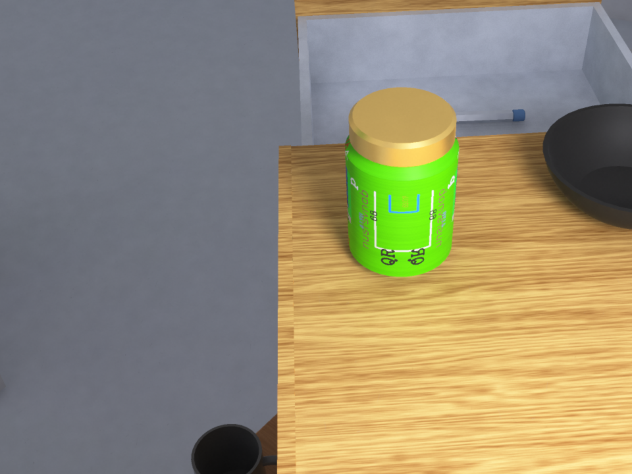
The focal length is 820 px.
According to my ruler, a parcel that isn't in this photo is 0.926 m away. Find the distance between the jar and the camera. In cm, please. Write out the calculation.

Physical span: about 10.4 cm
Endpoints: (402, 87), (402, 276)
Span in pixels = 276 - 87 = 189 px
Distance from the camera = focal length * physical span / span in pixels = 820 * 10.4 / 189 = 45.1 cm
